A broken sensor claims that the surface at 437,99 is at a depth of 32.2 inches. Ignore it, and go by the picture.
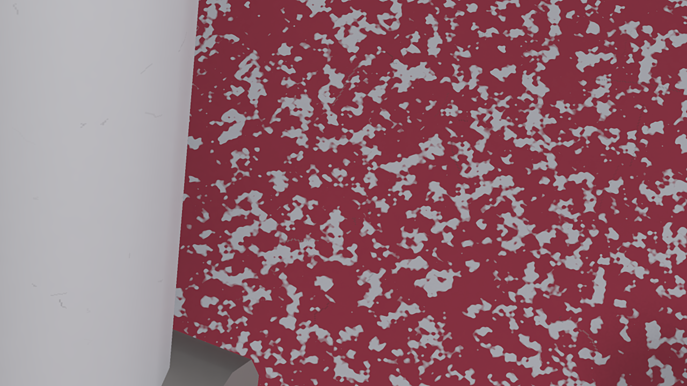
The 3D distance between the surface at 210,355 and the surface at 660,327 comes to 11.8 inches.
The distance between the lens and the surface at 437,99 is 42 inches.
